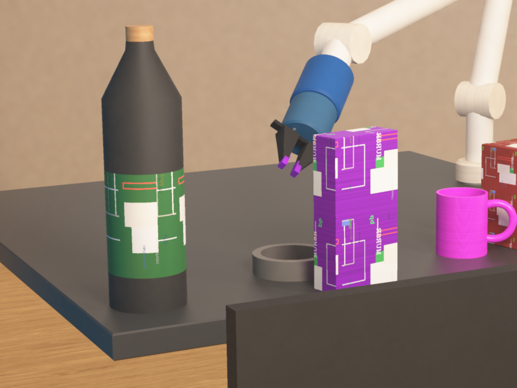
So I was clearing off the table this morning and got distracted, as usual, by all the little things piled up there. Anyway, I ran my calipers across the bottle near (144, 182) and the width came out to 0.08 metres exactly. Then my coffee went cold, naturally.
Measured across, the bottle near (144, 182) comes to 0.08 metres.
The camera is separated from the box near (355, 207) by 1.44 metres.
